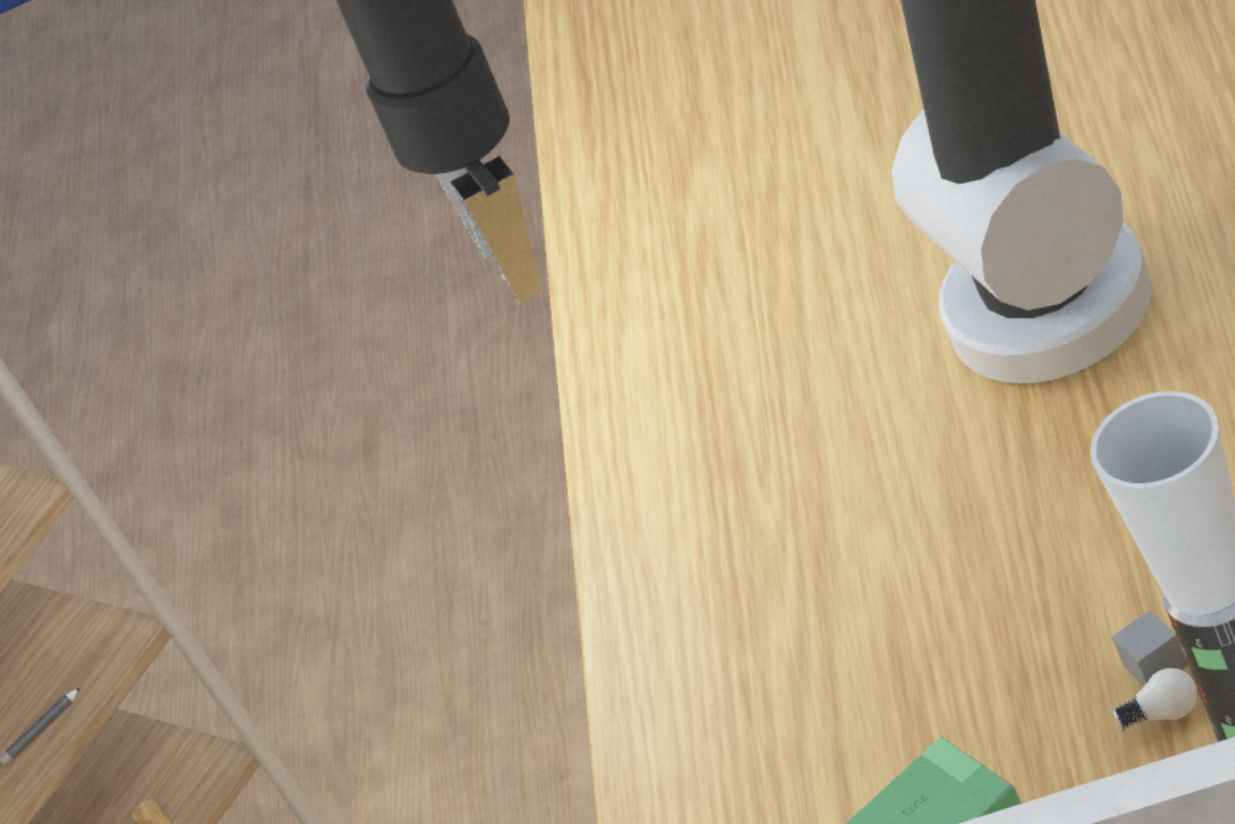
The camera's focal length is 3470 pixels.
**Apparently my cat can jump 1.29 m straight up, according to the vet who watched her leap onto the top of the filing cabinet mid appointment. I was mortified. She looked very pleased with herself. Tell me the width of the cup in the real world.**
About 0.06 m

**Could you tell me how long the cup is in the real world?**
About 0.12 m

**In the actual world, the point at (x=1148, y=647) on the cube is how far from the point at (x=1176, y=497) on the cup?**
About 0.4 m

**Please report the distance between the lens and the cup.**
About 1.71 m

